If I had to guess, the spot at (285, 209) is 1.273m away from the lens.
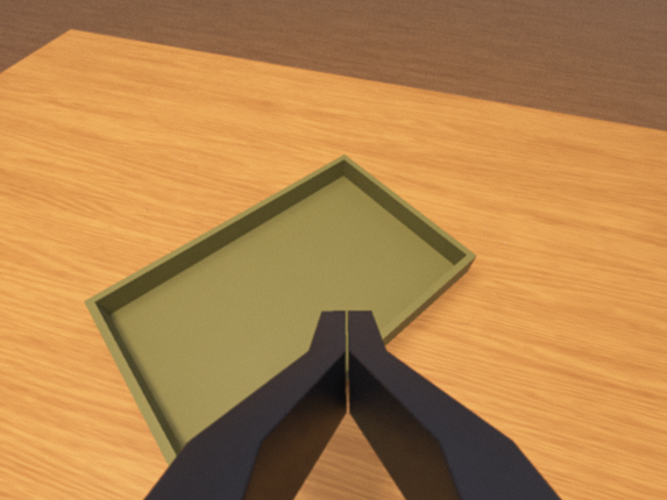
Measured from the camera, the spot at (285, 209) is 0.399m away.
